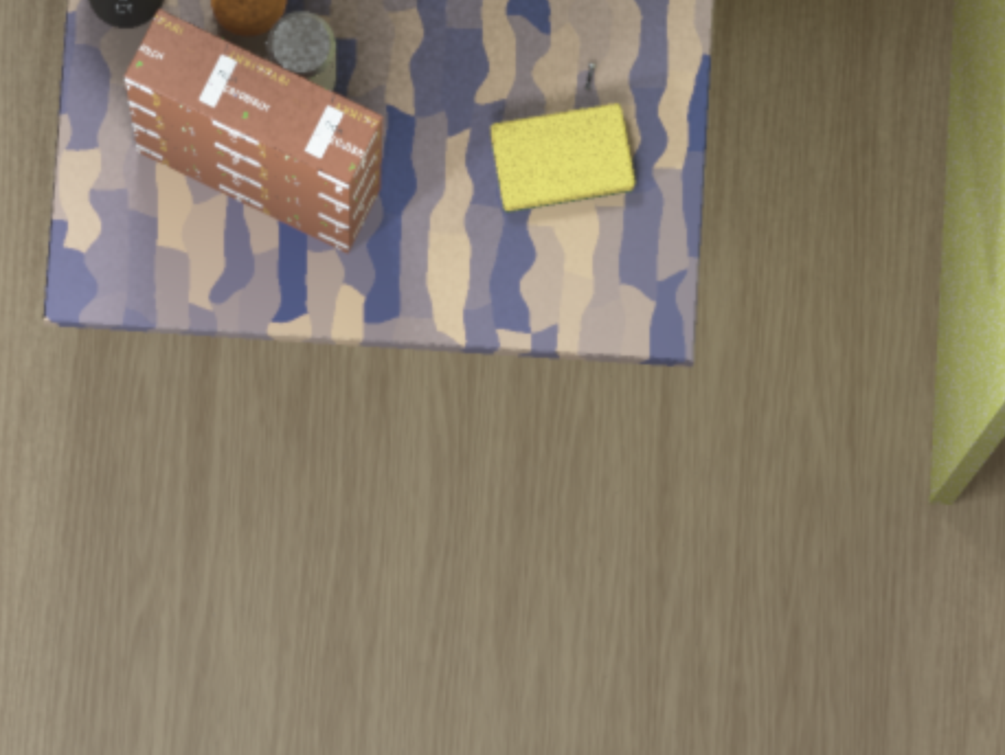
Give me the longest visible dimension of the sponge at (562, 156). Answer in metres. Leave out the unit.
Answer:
0.1
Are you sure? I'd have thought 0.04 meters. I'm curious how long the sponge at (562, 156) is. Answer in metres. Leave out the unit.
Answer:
0.1
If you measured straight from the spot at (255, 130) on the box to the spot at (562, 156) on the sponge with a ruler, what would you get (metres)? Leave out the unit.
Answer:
0.37
